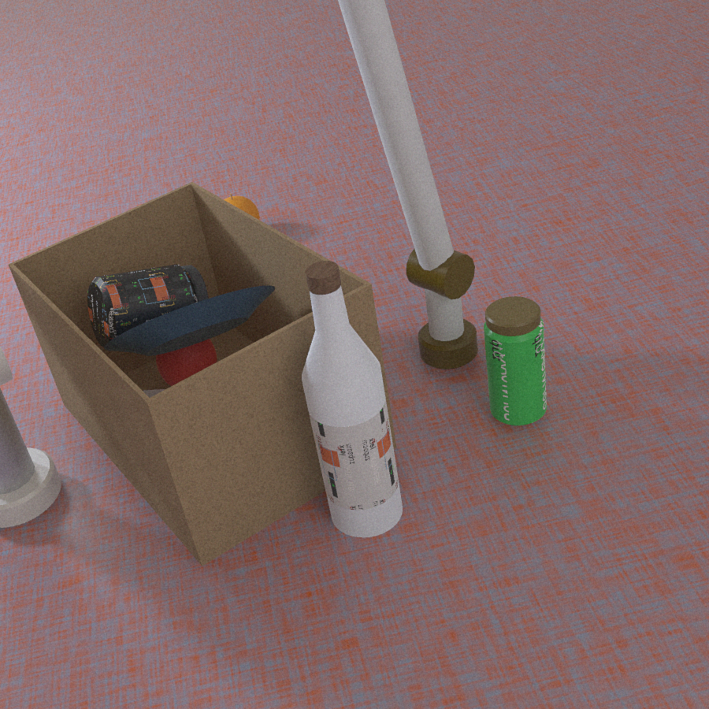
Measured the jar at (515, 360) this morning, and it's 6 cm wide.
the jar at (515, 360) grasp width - 6 cm.
